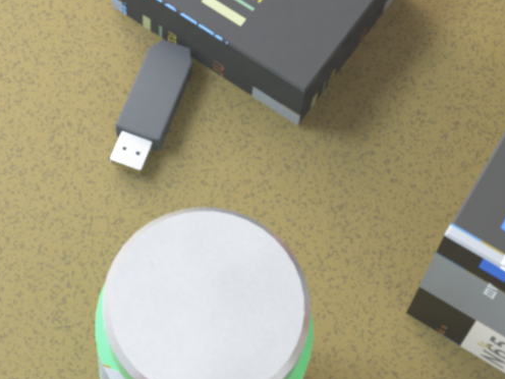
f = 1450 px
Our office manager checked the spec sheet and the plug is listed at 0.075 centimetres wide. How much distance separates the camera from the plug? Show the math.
0.075 centimetres can't be right, so I'll go by the picture.
Real span ≈ 1.8 cm
Endpoints: (128, 97), (173, 115)
Apparent span = √((173 − 128)² + (115 − 97)²) = 48 px
Depth = focal length × real span ÷ apparent span = 1450 × 1.8 ÷ 48 = 54.4 cm
